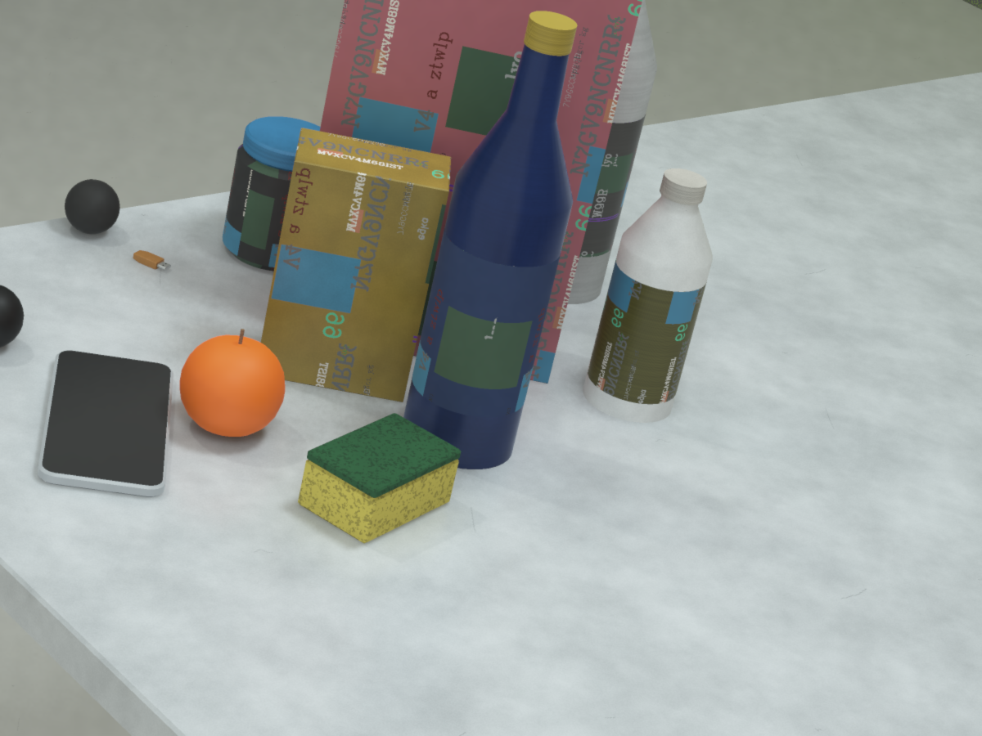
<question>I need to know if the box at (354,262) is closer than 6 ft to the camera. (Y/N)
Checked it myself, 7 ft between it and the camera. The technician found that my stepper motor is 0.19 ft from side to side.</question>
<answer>N</answer>
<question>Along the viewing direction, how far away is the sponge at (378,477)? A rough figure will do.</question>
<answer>Roughly 6 ft</answer>
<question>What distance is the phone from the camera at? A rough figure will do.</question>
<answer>Roughly 7 ft</answer>
